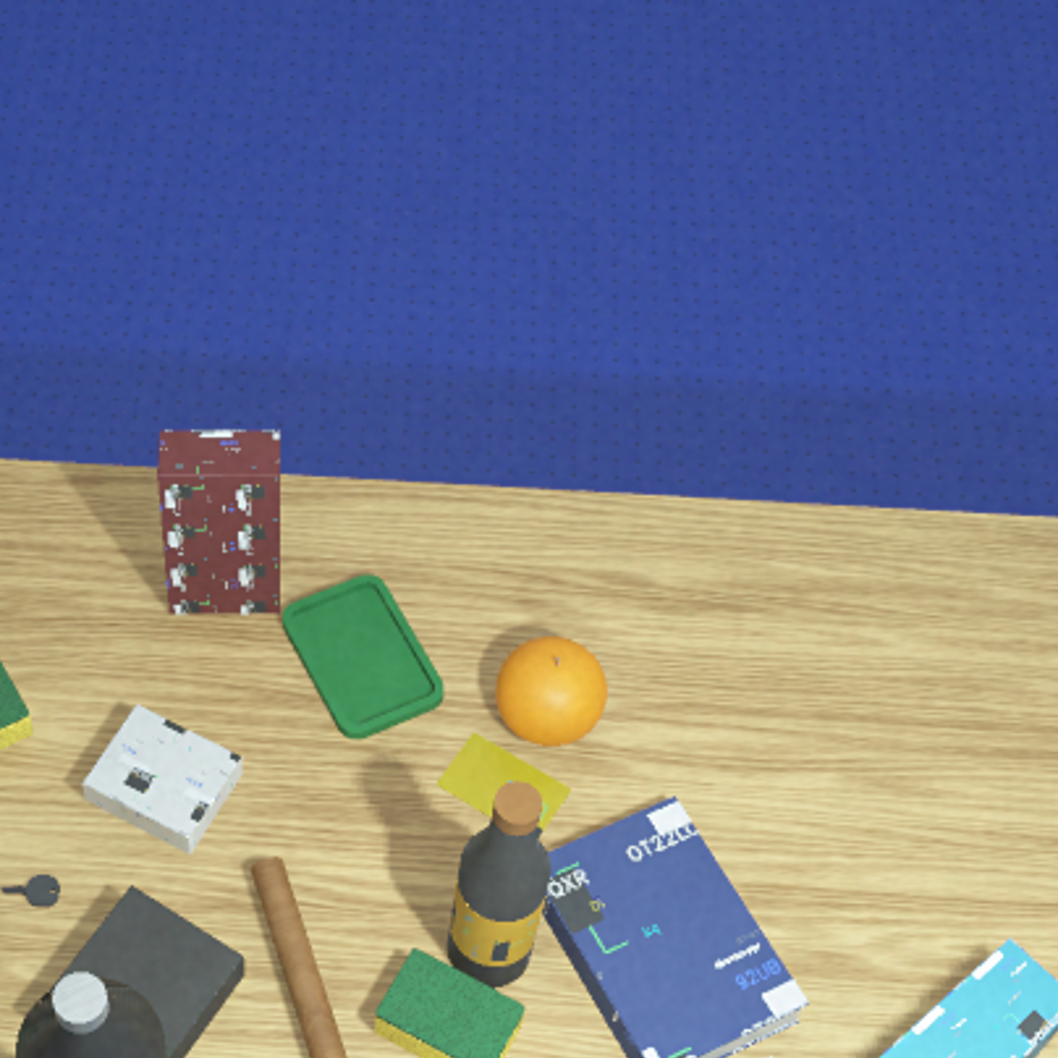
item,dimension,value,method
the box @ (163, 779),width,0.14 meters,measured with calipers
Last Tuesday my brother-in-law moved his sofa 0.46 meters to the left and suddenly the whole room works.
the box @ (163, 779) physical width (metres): 0.14
